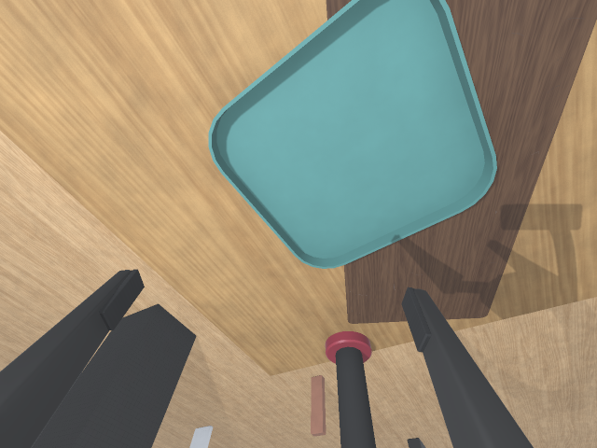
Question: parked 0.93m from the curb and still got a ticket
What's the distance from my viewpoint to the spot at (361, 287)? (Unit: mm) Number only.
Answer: 454

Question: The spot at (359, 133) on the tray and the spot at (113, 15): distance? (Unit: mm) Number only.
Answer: 273

